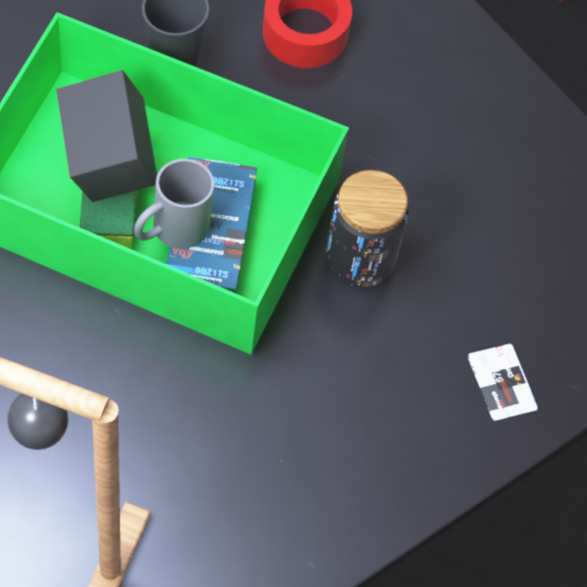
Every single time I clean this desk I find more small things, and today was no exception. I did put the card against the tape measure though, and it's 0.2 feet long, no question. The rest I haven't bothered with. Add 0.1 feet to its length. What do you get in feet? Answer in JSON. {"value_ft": 0.3}
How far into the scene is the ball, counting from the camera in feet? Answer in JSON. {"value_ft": 4}
